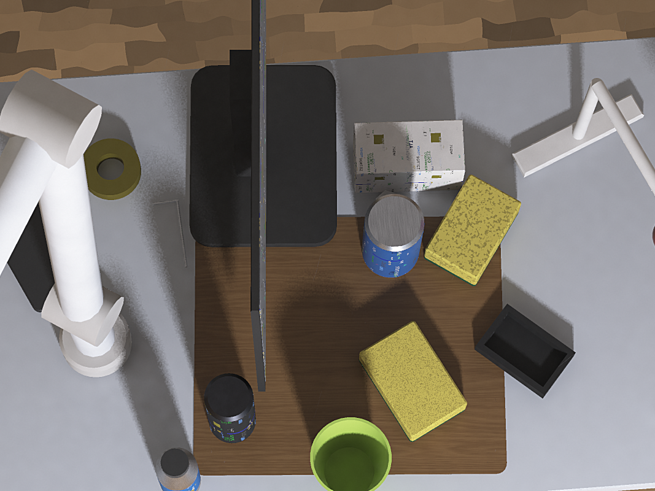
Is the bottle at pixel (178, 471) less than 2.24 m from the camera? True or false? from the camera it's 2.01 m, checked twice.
True
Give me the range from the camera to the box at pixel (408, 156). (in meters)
The depth is 2.13 m.
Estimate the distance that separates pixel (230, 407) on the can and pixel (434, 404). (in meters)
Straight line: 0.21 m.
